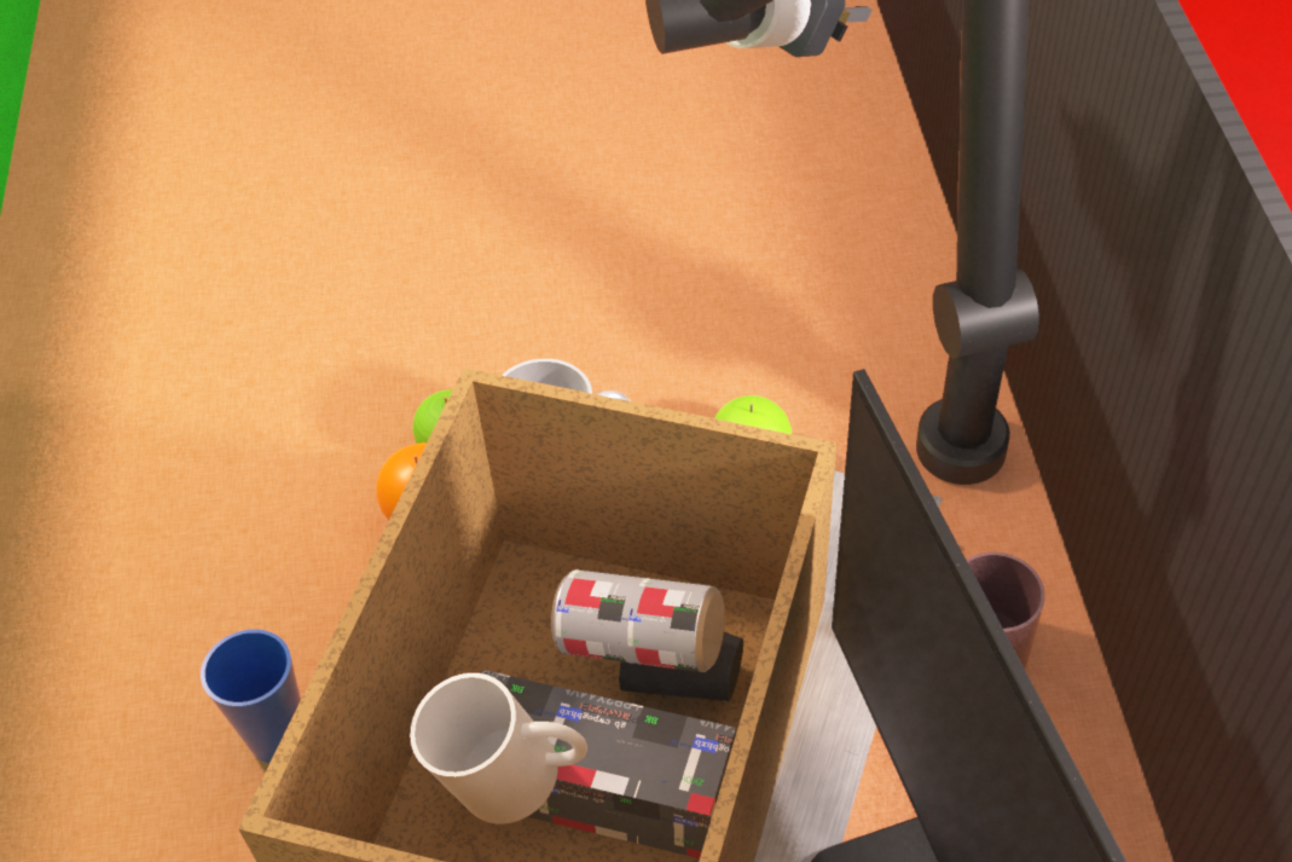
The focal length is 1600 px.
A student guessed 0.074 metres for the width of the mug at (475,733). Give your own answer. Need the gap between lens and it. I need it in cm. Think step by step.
Physical span: about 7.5 cm
Edge pixels: (449, 790), (521, 707)
Span in pixels = sqrt((521 - 449)^2 + (790 - 707)^2) = 110 px
Distance from the camera = focal length * physical span / span in pixels = 1600 * 7.5 / 110 = 109.1 cm
